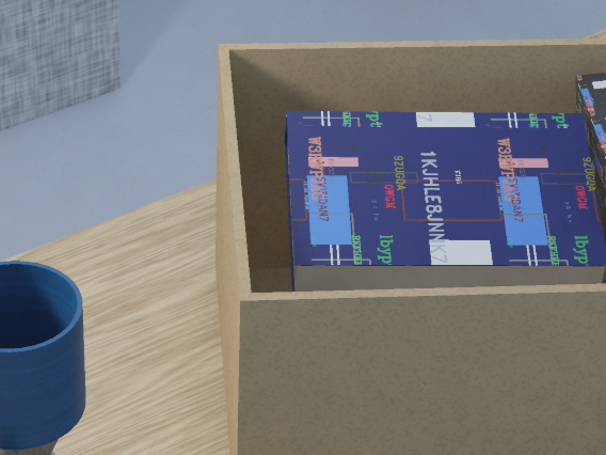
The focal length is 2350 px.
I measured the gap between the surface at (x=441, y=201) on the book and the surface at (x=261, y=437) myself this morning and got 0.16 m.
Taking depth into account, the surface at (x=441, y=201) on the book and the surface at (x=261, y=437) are 0.16 m apart.
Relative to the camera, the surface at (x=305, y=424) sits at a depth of 1.22 m.
